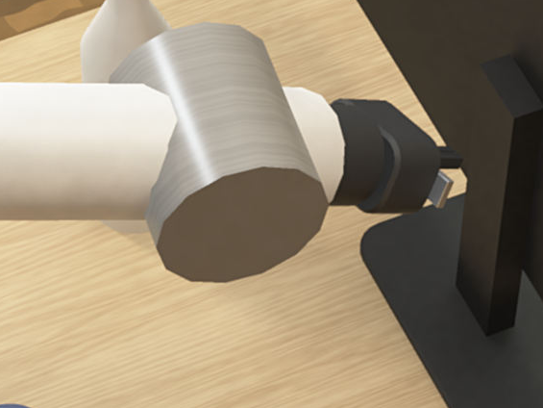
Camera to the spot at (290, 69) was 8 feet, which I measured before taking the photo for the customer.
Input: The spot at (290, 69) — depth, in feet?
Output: 8 feet
